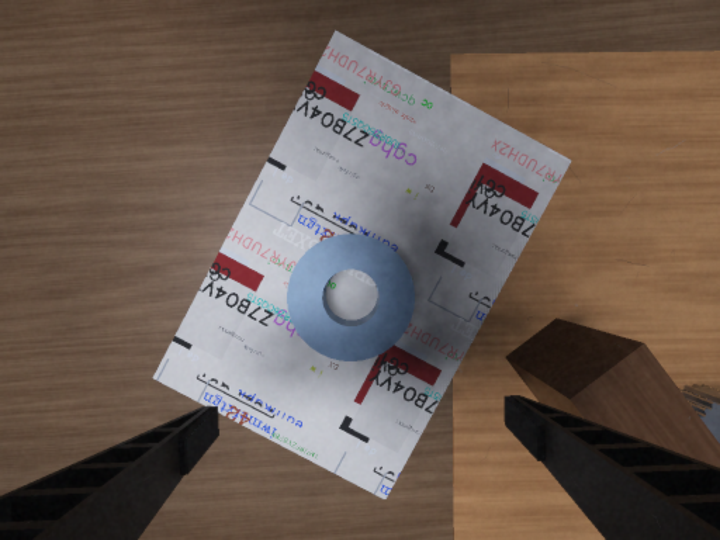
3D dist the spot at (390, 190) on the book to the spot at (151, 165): 6 inches
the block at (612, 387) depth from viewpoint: 6 inches
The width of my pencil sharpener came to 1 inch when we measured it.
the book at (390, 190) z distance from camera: 8 inches
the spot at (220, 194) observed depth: 8 inches
